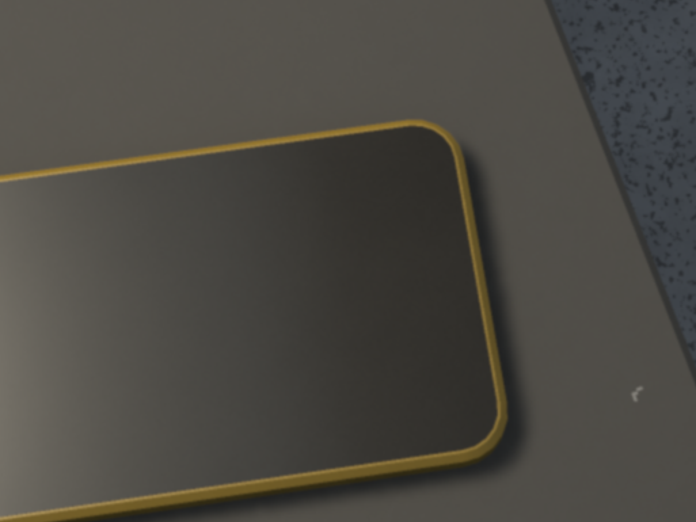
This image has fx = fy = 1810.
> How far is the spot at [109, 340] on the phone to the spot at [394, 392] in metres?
0.058
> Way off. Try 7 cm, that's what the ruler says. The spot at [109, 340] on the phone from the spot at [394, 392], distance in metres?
0.07
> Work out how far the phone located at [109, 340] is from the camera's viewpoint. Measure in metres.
0.439
